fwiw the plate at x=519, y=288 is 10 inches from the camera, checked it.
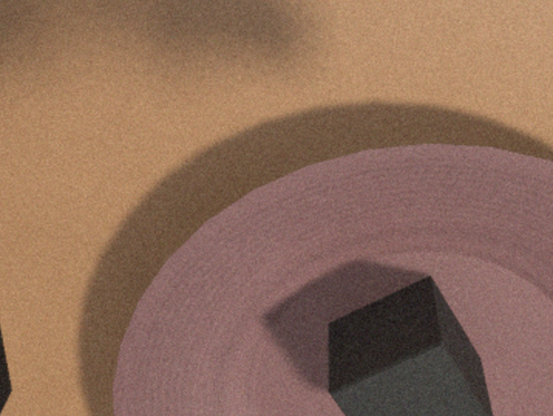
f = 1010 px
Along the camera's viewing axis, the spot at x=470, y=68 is 9 inches out.
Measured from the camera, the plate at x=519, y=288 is 10 inches away.
